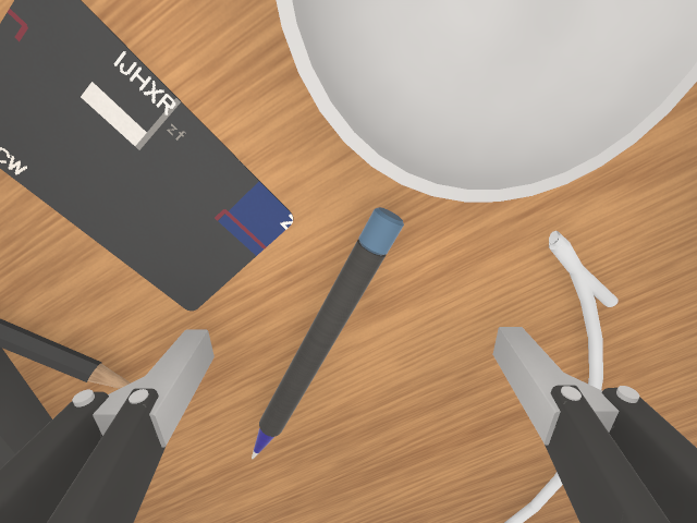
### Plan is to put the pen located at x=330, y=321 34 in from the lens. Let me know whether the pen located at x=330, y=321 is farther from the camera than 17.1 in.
no

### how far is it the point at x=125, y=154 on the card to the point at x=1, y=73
Estimated: 1.3 in.

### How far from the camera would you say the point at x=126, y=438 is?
Maybe 3.1 in.

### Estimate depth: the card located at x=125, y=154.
Somewhere near 3.9 in.

